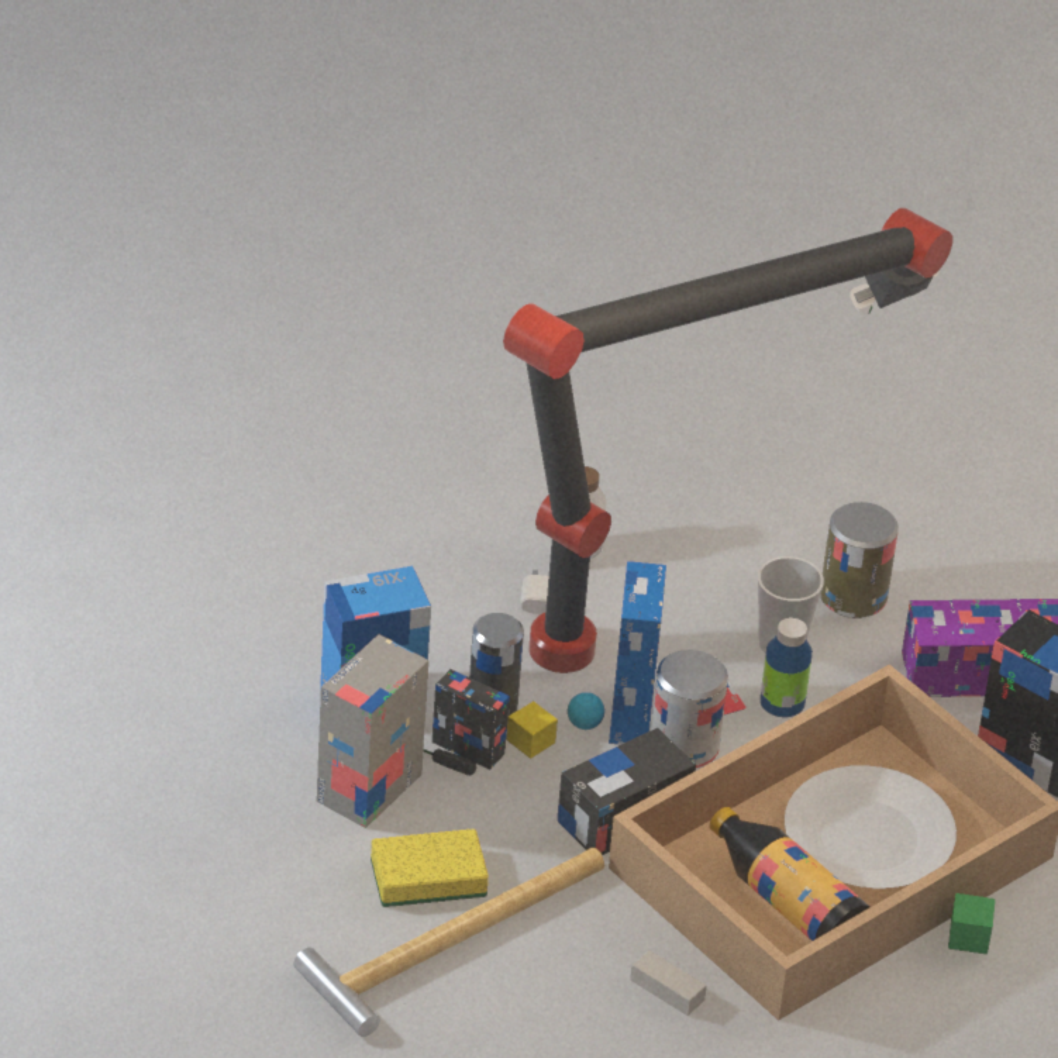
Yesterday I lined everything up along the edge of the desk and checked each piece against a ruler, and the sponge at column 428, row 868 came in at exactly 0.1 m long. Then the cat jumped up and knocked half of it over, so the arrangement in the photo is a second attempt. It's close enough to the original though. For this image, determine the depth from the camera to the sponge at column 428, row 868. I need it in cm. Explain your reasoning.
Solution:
True span = 10.0 cm, as given
Opposite edges: (373, 873), (484, 862)
Span in pixels = √((484 − 373)² + (873 − 862)²) = 112 px
Focal length ≈ 4610 px
Depth = focal length × true span / span in pixels = 4610 × 10.0 / 112 = 411.6 cm
